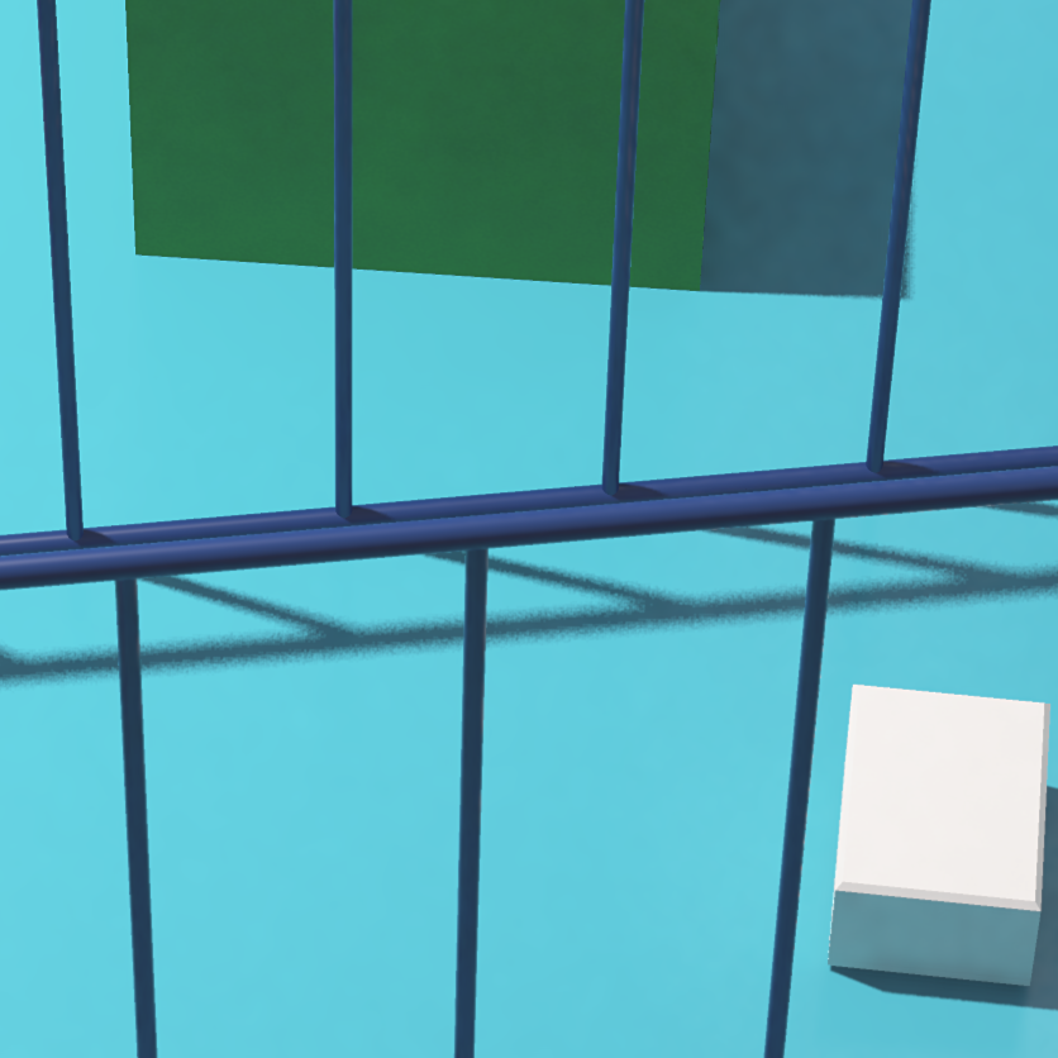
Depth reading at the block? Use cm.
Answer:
77.2
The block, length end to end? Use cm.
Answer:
4.8
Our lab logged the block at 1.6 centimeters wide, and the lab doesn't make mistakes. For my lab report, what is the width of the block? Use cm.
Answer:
1.6
